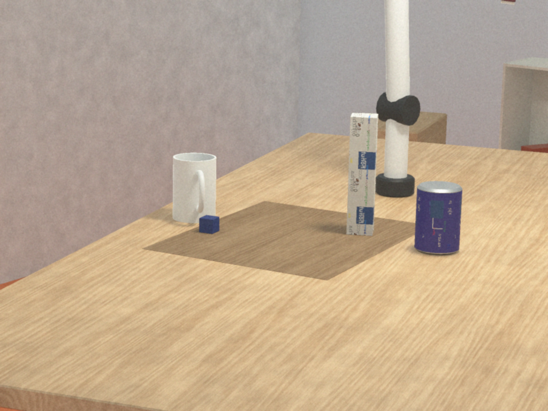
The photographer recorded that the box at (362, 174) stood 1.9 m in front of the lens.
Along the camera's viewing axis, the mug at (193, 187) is 1.95 m out.
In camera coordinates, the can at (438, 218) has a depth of 1.82 m.
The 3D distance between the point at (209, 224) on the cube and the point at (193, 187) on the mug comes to 0.07 m.
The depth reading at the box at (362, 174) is 1.9 m.
